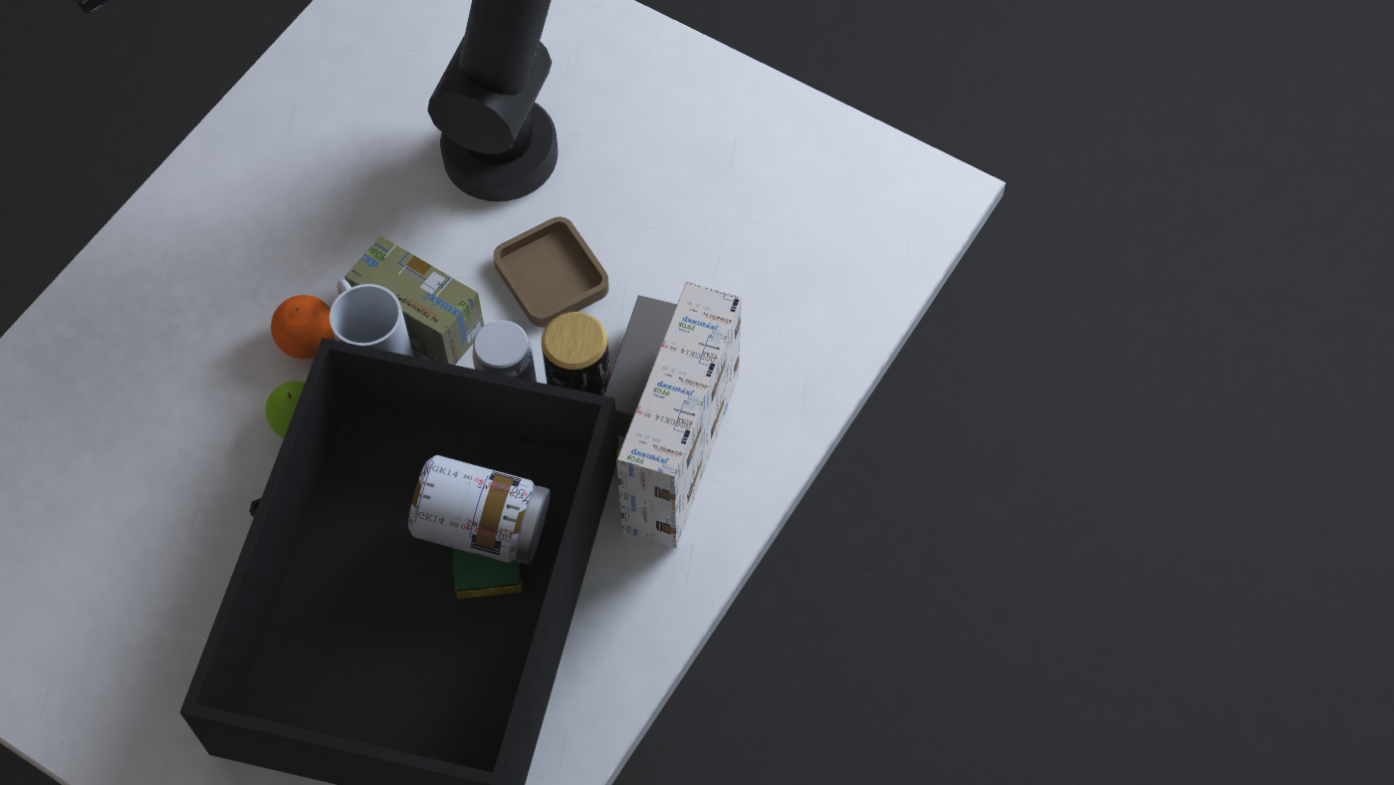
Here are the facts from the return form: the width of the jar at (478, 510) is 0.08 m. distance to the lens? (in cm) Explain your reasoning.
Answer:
True size ≈ 8.0 cm (as stated)
Opposite edges: (467, 551), (489, 469)
Size in pixels = sqrt((489 - 467)^2 + (551 - 469)^2) = 85 px
Focal length ≈ 1940 px
Distance = focal length * true size / size in pixels = 1940 * 8.0 / 85 = 182.6 cm
